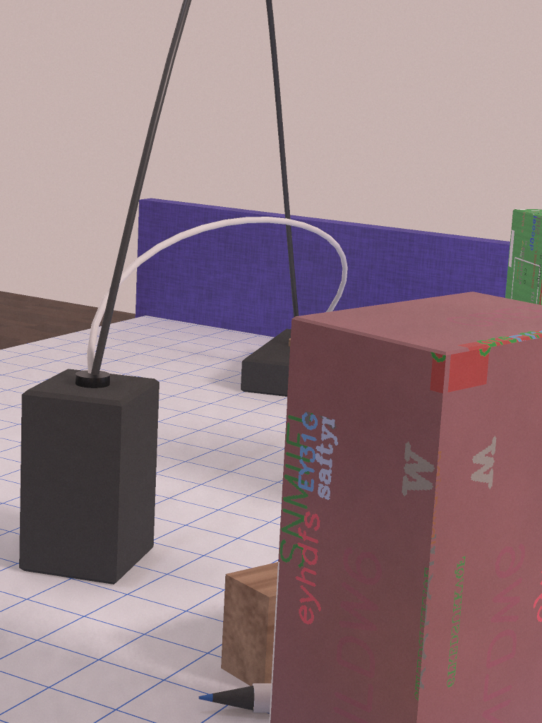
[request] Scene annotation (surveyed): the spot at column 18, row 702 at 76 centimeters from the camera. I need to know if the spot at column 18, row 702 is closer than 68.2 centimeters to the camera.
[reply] No.
